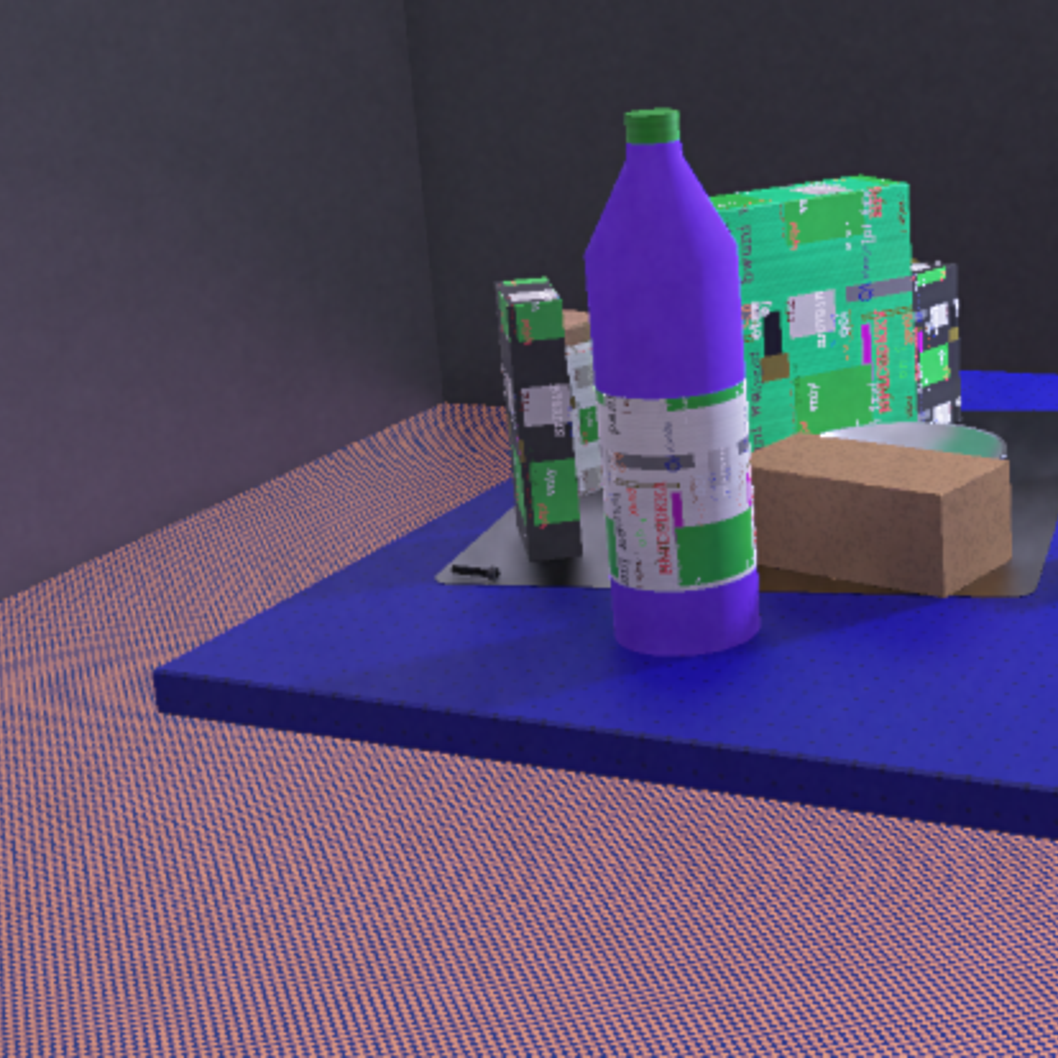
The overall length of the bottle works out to 0.31m.
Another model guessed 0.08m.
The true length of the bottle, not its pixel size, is 0.31m.
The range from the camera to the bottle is 1.2m.
